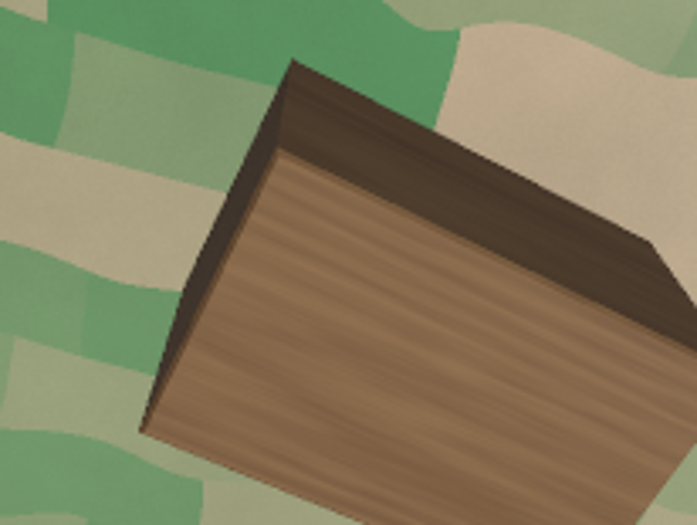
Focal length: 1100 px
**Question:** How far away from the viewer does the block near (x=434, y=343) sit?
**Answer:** 17 centimeters

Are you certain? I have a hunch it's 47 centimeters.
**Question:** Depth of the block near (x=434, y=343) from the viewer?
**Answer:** 17 centimeters

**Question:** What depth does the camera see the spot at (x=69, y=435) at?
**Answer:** 24 centimeters

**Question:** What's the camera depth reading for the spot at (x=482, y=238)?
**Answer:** 17 centimeters

